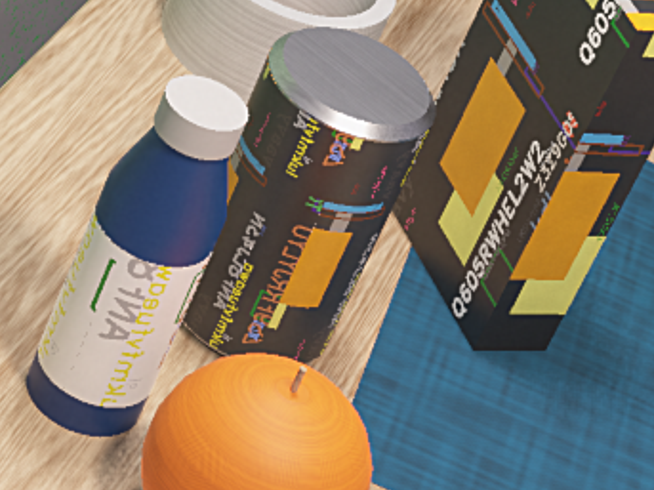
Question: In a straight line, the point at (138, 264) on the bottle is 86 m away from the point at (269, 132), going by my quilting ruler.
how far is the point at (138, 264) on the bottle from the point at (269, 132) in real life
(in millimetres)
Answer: Roughly 86 mm. The 86 m figure must have the wrong number or unit.

